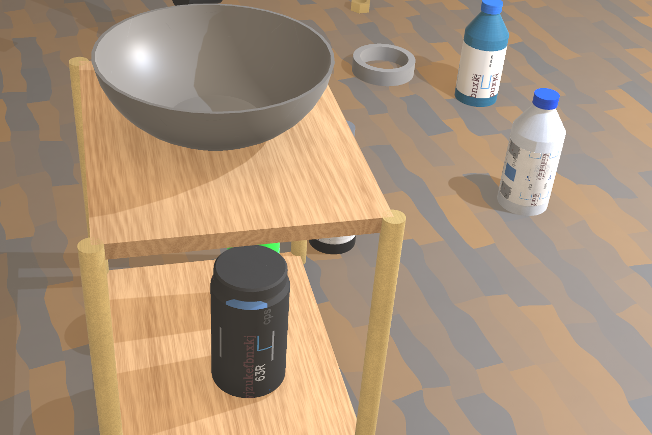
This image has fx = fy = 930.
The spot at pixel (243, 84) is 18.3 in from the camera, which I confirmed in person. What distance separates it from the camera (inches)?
18.3 in
